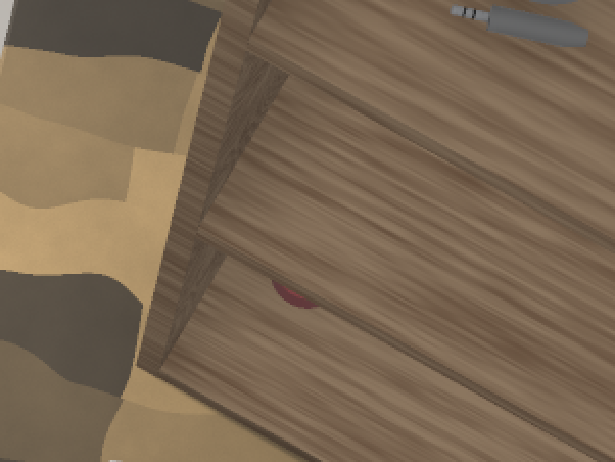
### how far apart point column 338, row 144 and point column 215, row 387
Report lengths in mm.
215 mm.

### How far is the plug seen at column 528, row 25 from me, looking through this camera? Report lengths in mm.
1150 mm.

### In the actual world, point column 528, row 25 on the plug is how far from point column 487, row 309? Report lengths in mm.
220 mm.

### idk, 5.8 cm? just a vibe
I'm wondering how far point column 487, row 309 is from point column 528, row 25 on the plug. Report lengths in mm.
220 mm.

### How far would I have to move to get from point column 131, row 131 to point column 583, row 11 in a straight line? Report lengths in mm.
459 mm.

